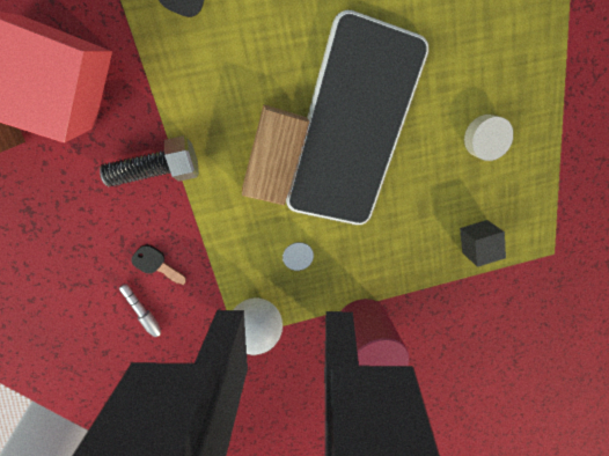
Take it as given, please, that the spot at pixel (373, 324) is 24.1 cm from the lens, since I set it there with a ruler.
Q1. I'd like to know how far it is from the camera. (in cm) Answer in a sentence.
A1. You said it's 24.1 cm.

